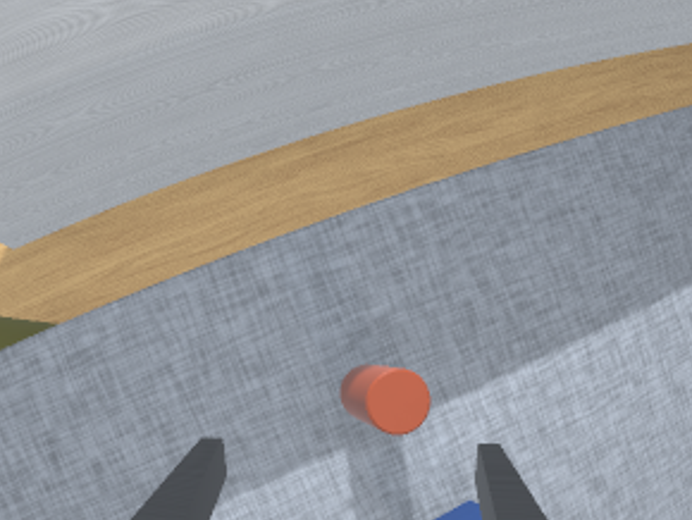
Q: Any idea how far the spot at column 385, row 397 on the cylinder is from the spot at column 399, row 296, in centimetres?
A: 10.6 cm
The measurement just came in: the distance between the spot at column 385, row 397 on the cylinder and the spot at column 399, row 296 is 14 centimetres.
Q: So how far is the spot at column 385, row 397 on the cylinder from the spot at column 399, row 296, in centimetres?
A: 14 cm
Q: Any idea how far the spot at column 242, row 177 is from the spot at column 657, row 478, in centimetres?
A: 123.9 cm
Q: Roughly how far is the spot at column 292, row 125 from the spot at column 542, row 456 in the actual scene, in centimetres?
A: 107.4 cm
